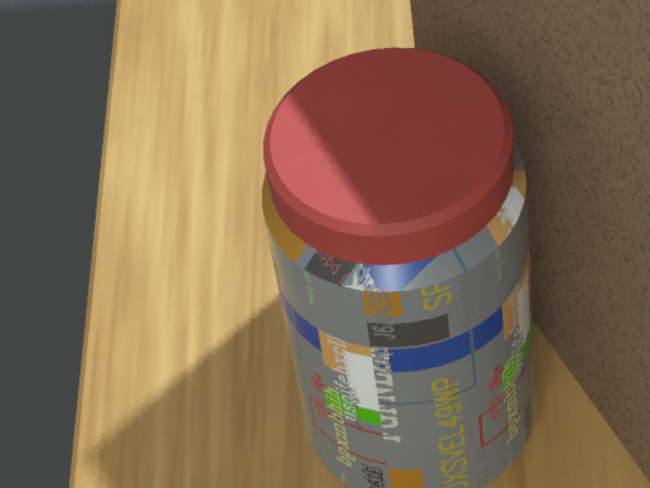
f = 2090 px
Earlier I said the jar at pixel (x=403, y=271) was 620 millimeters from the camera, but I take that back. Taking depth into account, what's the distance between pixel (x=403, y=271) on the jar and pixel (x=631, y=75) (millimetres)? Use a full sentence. Pixel (x=403, y=271) on the jar and pixel (x=631, y=75) are 73 millimeters apart.
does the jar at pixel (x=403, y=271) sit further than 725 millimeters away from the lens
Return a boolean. False
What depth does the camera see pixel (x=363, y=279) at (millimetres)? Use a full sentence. Pixel (x=363, y=279) has a depth from the camera of 502 millimeters.
